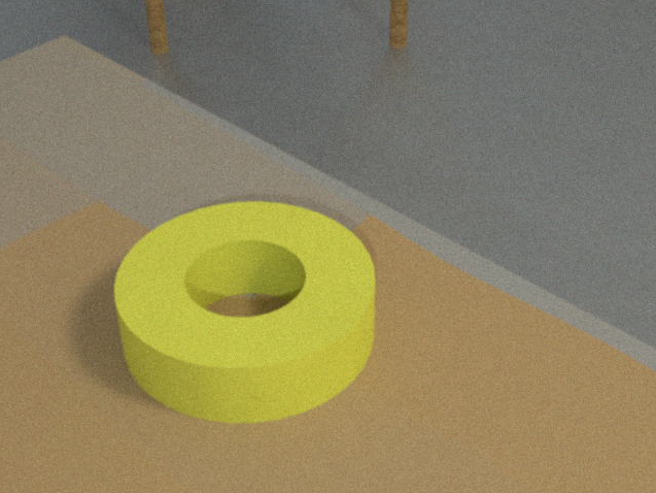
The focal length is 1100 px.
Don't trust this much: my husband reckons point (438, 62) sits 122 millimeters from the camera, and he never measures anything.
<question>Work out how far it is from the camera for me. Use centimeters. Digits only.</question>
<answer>170</answer>
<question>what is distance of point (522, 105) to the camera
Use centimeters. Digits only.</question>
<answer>159.4</answer>
